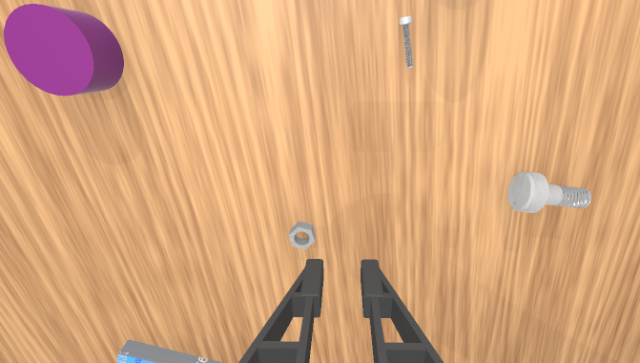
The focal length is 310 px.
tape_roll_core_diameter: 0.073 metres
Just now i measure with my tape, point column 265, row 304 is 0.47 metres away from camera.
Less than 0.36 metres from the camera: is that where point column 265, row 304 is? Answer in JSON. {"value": false}
